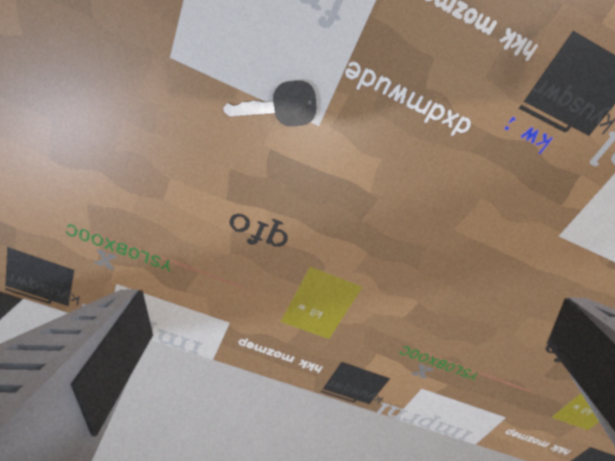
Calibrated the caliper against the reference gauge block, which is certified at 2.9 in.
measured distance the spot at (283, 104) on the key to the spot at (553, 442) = 18 in.
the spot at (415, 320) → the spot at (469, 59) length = 8 in.
